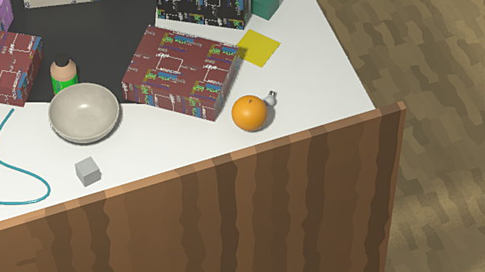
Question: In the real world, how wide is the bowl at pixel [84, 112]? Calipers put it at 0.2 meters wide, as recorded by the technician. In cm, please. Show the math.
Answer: Physical size = 20.0 cm (from the question)
Answer: 20.0 cm
